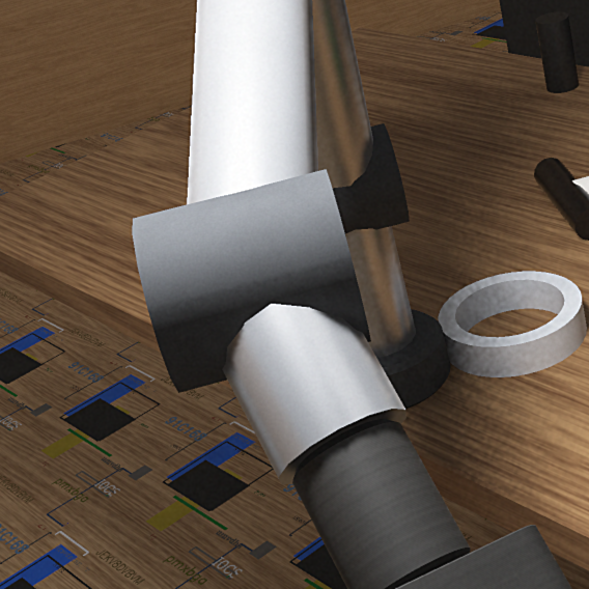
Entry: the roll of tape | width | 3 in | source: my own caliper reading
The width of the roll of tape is 3 in.
